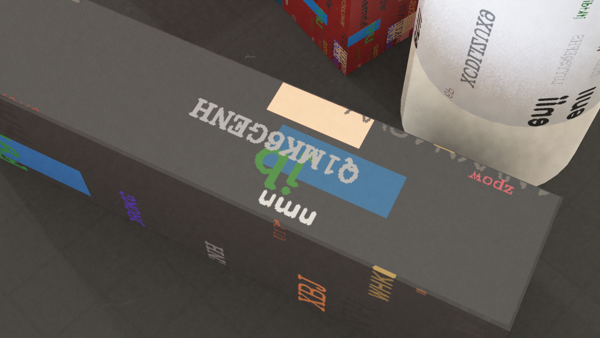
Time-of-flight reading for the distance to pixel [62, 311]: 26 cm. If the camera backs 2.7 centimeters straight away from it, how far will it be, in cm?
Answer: 28.7
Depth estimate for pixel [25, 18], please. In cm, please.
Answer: 25.2
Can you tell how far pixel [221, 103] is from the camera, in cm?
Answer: 23.8
